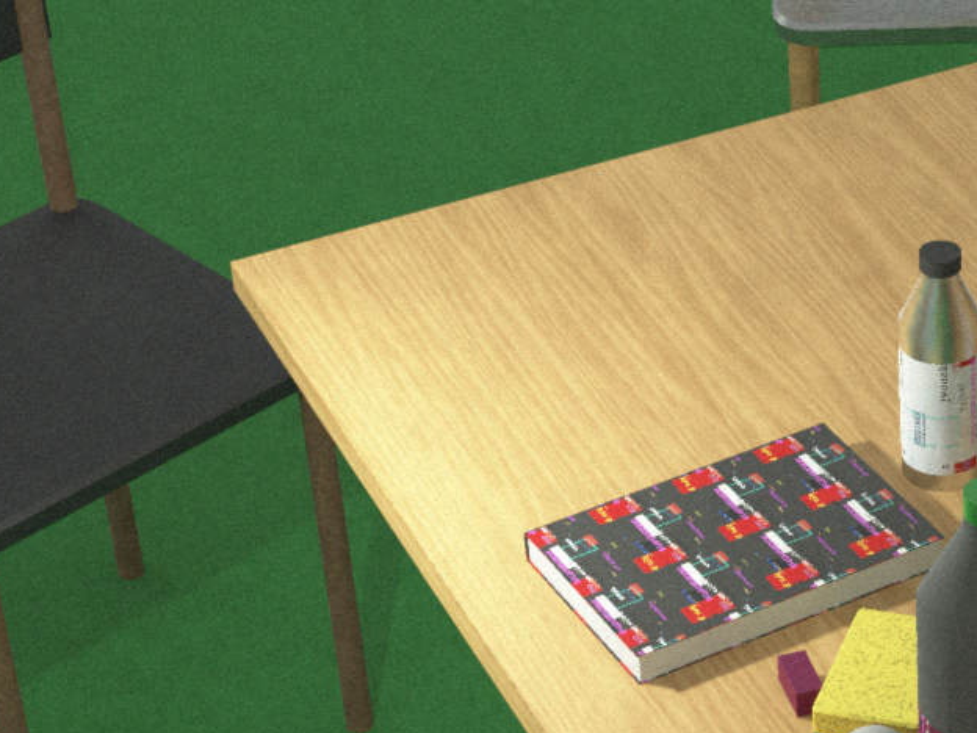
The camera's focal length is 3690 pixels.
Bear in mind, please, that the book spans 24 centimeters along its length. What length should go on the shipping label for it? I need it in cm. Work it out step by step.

Real span ~ 24.0 cm (given)
No estimate is needed, so the answer is 24.0 cm.
